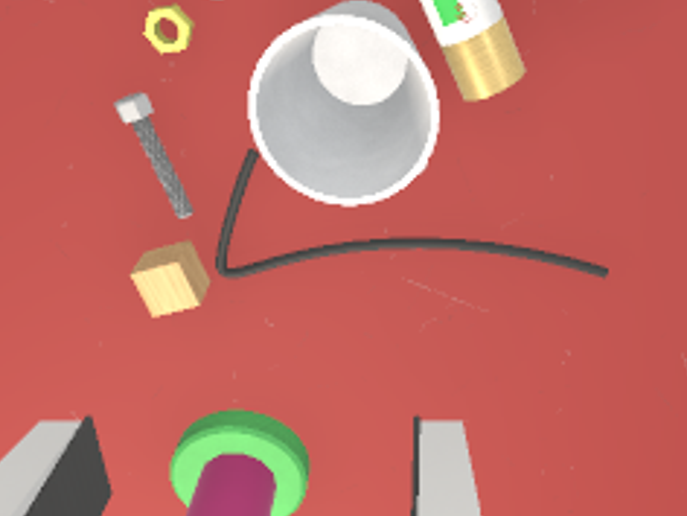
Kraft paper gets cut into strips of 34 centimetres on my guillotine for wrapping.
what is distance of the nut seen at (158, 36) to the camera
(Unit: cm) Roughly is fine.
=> approx. 42 centimetres
